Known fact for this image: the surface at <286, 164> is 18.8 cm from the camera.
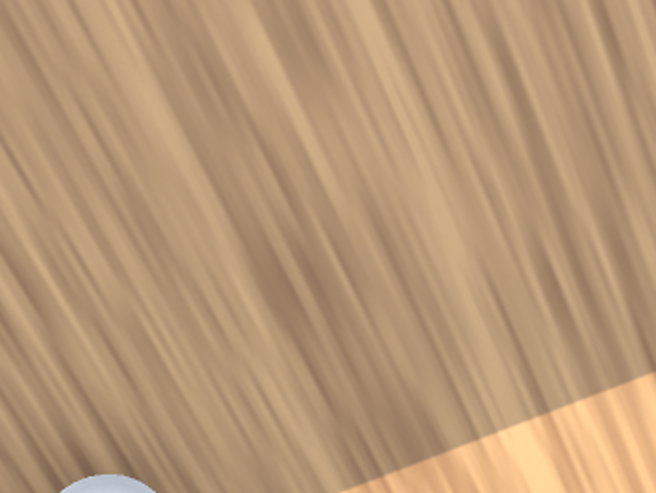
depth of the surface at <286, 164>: 18.8 cm
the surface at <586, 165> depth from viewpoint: 18.8 cm
